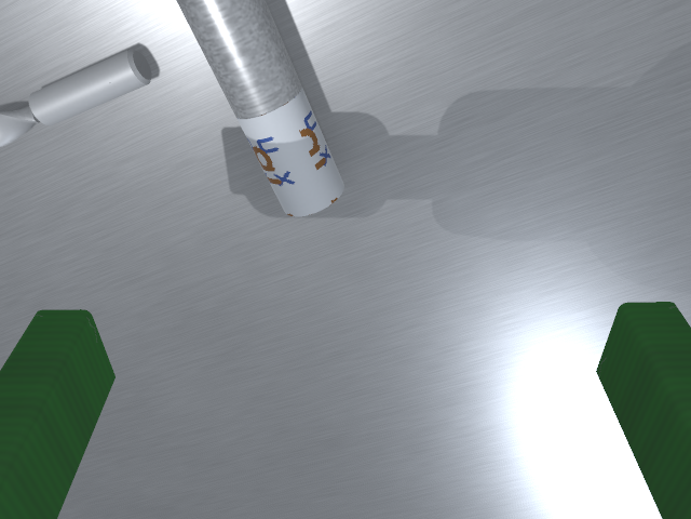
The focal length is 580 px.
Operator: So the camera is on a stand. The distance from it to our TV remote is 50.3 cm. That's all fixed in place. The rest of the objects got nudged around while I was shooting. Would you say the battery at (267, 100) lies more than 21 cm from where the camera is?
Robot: no
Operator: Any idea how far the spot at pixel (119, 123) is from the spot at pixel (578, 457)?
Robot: I'd say 21.5 cm.
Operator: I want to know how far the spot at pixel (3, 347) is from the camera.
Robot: Its depth is about 21.5 cm.
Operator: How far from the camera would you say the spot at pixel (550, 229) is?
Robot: I'd say 17.7 cm.
